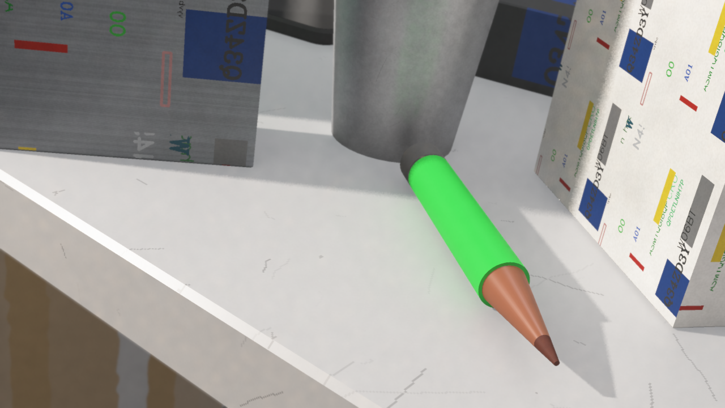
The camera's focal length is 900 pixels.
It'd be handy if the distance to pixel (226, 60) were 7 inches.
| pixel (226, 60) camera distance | 11 inches |
